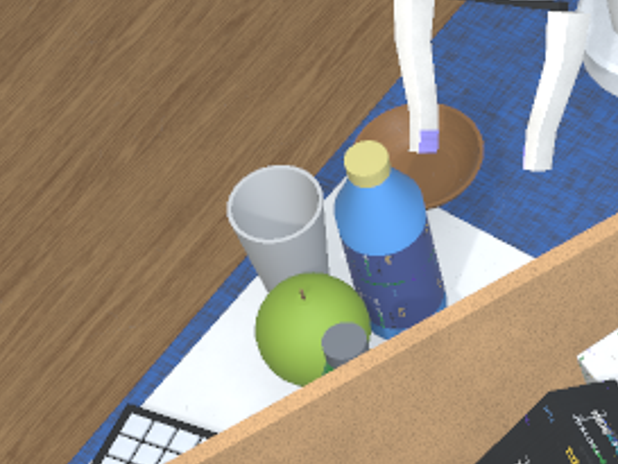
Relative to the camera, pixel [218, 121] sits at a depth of 3.97 meters.
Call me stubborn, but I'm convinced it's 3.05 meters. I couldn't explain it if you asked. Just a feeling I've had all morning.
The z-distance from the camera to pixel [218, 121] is 3.97 meters.
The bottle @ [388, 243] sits 2.69 meters from the camera.
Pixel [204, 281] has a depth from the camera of 3.86 meters.
